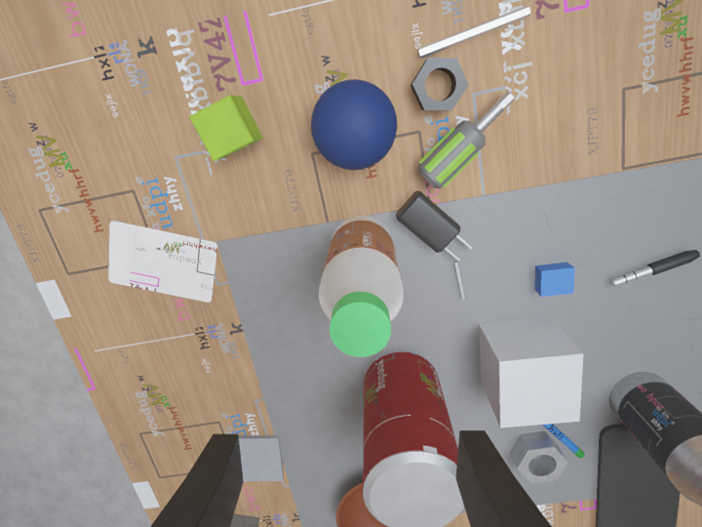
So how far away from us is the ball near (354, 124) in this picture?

25.4 cm.

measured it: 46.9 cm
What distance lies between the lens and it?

46.9 cm.

